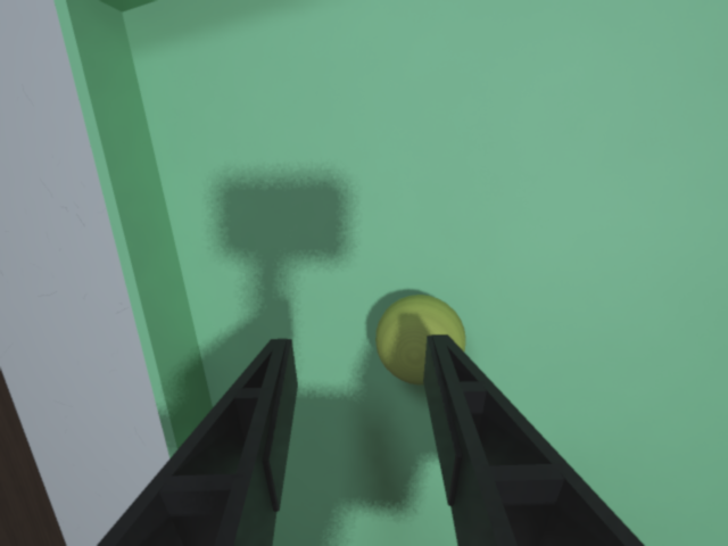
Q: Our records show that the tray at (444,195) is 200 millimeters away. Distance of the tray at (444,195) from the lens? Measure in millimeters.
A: 200 millimeters
